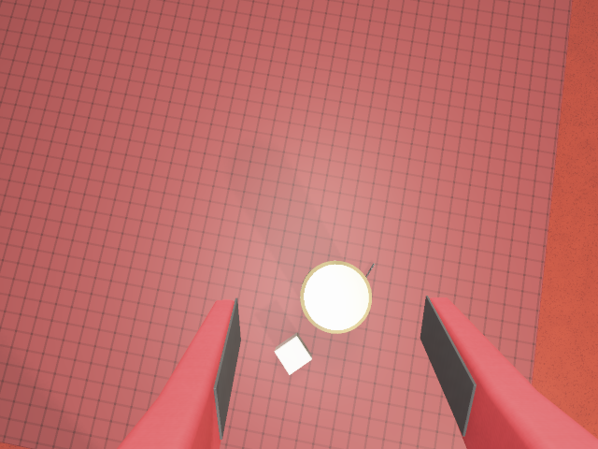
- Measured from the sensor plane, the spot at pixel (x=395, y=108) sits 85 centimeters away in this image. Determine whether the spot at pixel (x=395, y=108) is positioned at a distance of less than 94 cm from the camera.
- Yes.
